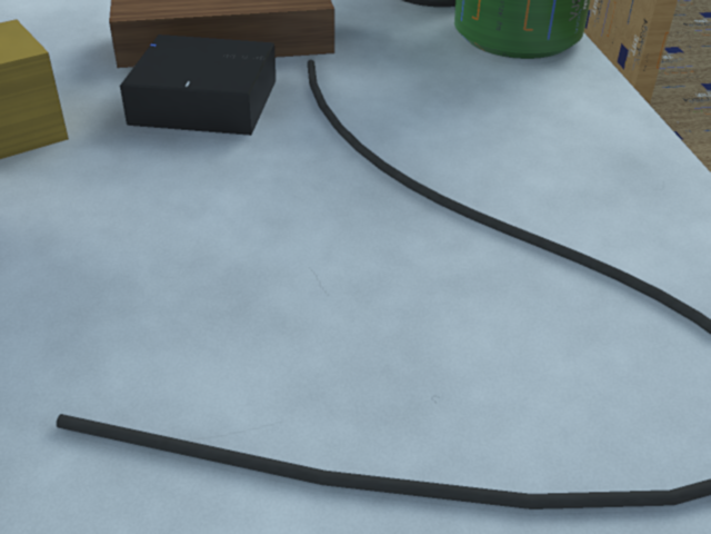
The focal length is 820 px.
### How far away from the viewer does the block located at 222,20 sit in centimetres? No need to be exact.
43 centimetres

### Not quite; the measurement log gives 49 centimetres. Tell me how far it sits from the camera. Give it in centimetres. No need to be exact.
49 centimetres

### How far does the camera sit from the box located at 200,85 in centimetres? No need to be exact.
43 centimetres

